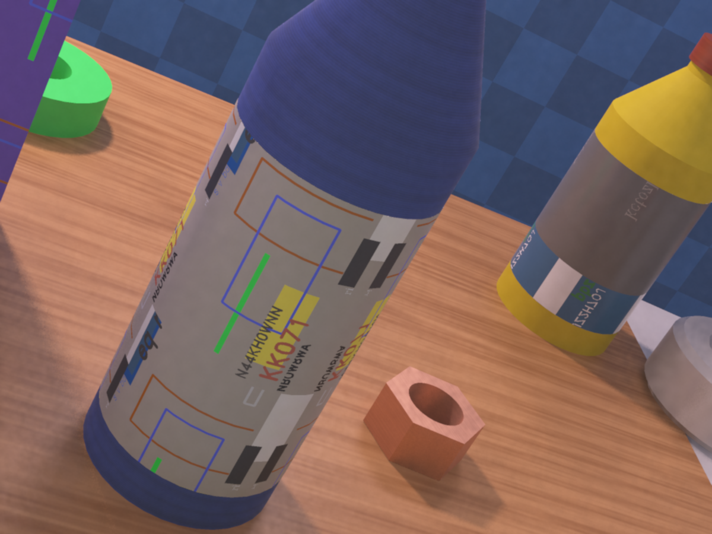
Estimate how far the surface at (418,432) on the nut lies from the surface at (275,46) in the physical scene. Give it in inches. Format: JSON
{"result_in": 7.2}

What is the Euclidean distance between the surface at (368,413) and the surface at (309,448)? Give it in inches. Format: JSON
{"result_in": 1.5}

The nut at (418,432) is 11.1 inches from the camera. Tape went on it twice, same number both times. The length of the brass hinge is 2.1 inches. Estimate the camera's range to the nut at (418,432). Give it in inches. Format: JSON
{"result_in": 11.1}

